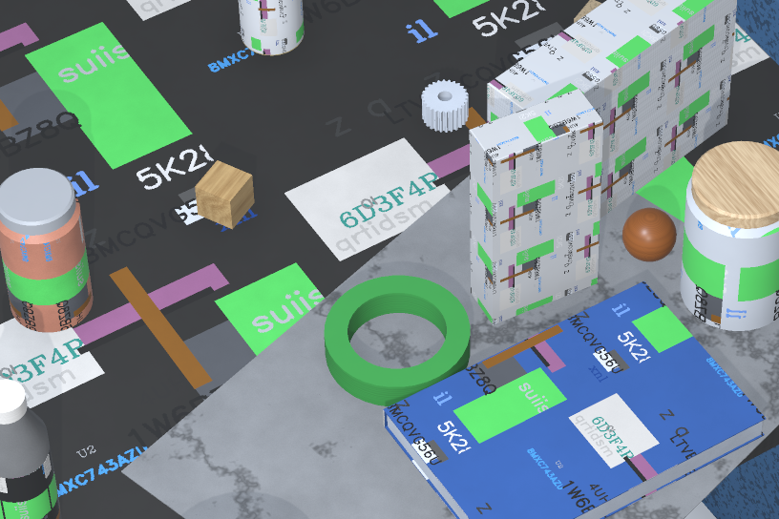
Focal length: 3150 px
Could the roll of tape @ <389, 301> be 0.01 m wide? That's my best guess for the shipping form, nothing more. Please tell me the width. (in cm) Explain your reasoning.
Depth ≈ 240.5 cm
Opposite edges: (328, 367), (460, 302)
Span in pixels = √((460 − 328)² + (367 − 302)²) = 147 px
Actual span = depth × span in pixels / focal length = 240.5 × 147 / 3150 = 11.2 cm
